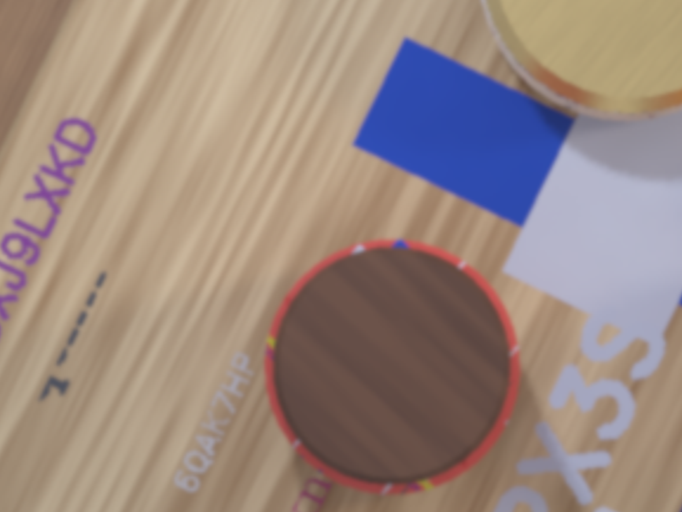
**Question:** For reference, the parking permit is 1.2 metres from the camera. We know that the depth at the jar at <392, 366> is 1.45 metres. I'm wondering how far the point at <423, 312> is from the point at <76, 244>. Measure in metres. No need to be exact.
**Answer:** 0.2 metres

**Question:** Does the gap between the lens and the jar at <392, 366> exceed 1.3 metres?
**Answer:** yes

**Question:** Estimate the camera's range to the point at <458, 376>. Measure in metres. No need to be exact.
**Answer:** 1.45 metres

